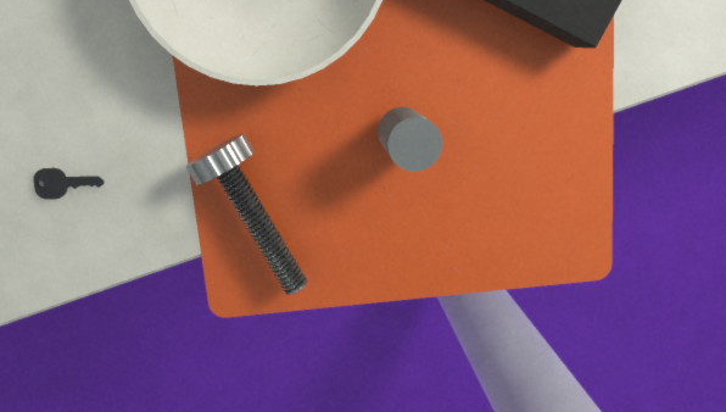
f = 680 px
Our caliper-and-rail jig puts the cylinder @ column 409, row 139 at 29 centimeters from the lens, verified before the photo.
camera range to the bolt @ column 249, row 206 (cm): 31.4
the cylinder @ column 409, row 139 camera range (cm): 29
